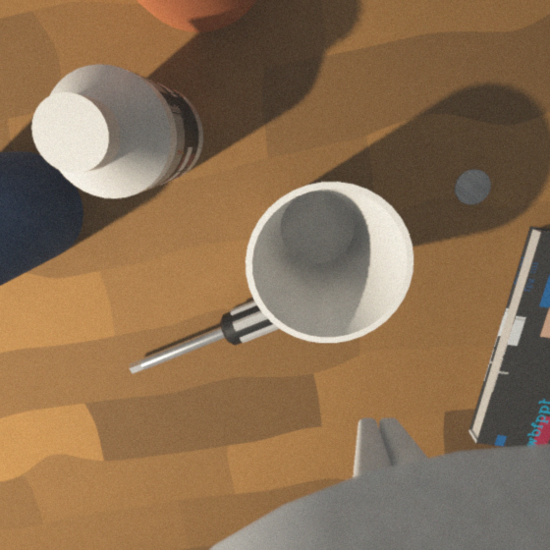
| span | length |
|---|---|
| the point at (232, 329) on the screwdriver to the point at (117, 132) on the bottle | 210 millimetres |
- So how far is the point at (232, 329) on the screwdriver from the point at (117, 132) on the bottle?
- 210 millimetres
